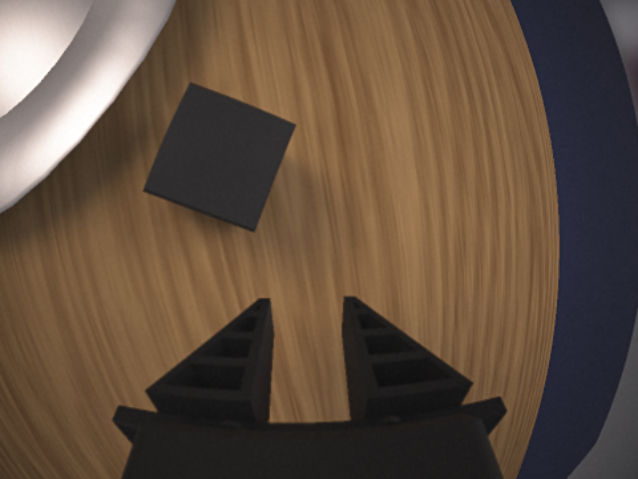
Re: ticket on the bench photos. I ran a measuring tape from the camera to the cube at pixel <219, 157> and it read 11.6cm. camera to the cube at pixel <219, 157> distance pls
It's 11.6cm away.

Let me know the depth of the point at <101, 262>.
14.4cm.

